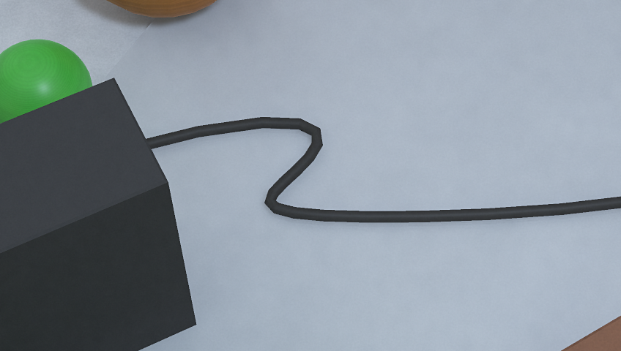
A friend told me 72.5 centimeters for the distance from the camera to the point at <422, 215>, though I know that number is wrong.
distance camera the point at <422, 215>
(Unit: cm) roughly 52.9 centimeters
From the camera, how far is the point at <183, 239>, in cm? roughly 53 centimeters
